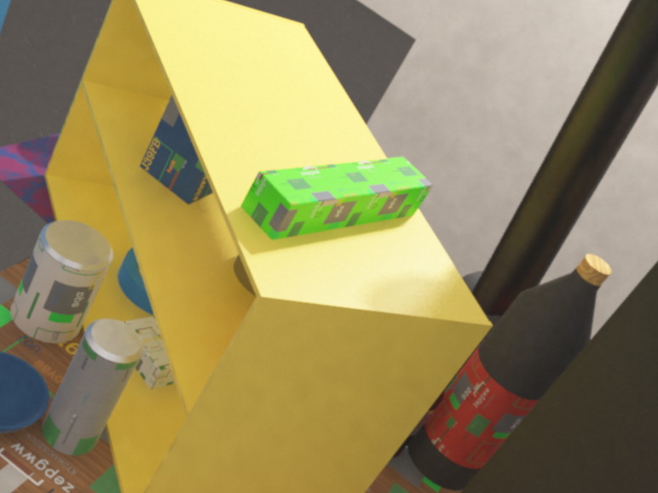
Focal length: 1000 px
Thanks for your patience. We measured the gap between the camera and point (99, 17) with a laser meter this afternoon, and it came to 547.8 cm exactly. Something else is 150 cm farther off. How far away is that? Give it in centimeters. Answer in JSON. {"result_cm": 697.8}
